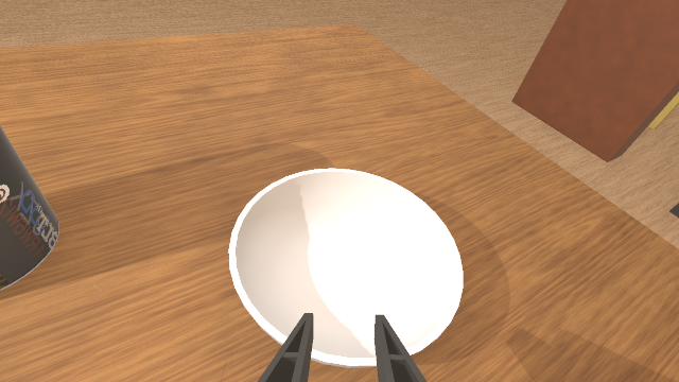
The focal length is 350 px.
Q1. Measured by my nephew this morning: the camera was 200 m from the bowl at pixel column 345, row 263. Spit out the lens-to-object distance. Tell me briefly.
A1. 200 m can't be right. It looks like about 202 mm.

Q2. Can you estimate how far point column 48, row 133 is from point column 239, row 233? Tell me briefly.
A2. Close to 186 mm.

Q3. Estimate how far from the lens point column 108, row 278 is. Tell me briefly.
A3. Maybe 180 mm.

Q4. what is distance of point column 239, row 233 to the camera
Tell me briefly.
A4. Somewhere near 173 mm.

